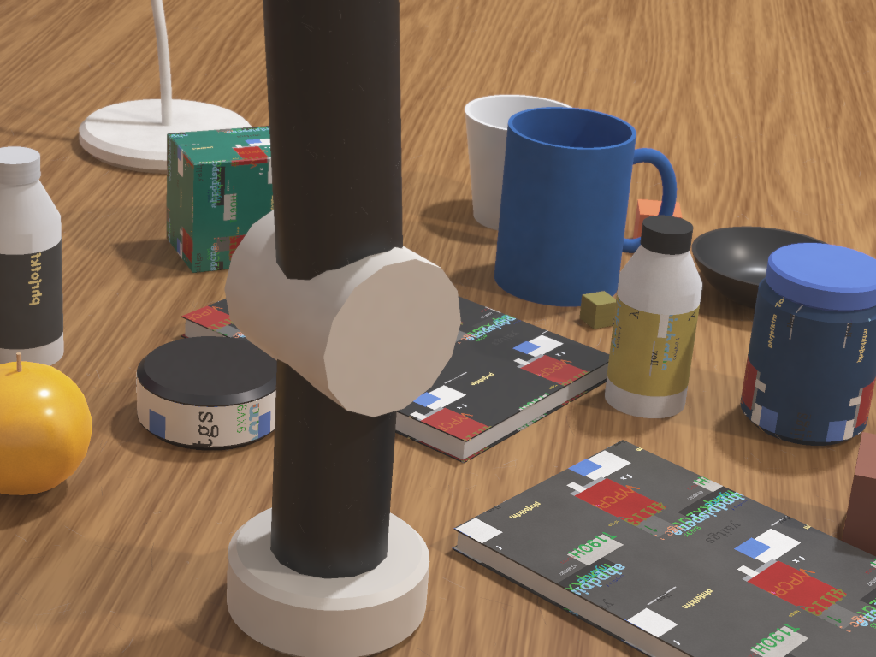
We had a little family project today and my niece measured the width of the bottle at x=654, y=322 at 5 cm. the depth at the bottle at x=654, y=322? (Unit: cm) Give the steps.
True size ≈ 5.0 cm, as given
Opposite edges: (615, 311), (696, 322)
Size in pixels = sqrt((696 - 615)^2 + (322 - 311)^2) = 82 px
Focal length ≈ 1790 px
Depth = focal length * true size / size in pixels = 1790 * 5.0 / 82 = 109.1 cm
